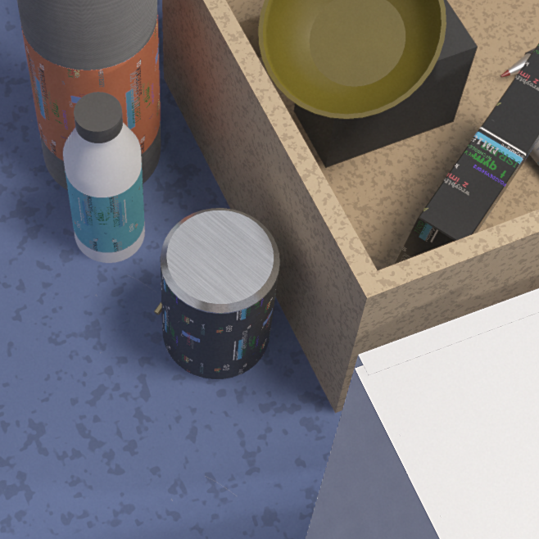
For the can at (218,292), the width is 2.8 inches.
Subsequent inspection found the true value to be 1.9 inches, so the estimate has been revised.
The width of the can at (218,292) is 1.9 inches.
